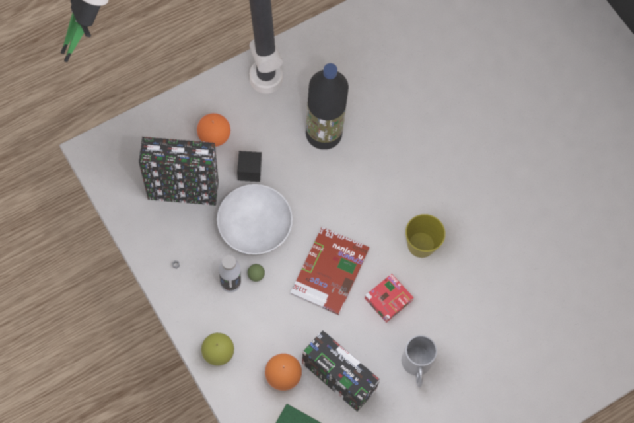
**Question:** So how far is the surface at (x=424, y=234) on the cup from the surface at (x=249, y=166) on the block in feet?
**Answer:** 1.4 feet

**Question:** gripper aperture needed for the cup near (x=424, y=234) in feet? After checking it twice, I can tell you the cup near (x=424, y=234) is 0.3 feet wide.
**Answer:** 0.3 feet

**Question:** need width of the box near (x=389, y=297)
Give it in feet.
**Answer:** 0.3 feet

